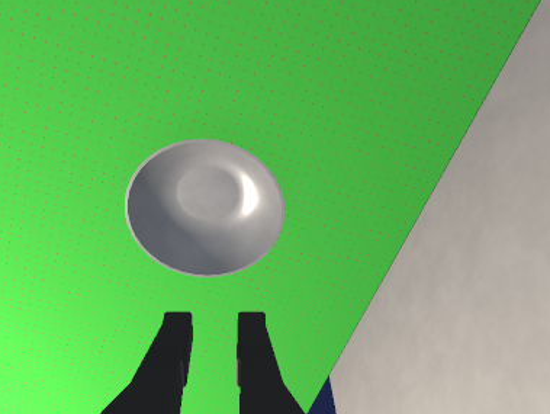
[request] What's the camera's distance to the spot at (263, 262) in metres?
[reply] 0.554 meters
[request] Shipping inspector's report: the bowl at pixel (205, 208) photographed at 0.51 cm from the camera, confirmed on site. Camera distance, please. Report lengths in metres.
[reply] I think there's been a mix-up: it looks like 0.51 meters, not 0.51 cm.
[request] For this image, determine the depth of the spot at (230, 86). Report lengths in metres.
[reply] 0.449 meters
